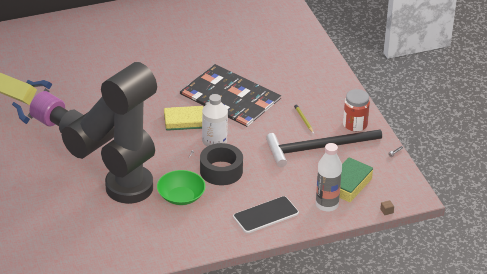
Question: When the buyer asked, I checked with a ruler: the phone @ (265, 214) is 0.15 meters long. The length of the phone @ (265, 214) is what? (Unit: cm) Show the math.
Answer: True size ~ 15.0 cm (your figure)
No estimate is needed, so the answer is 15.0 cm.
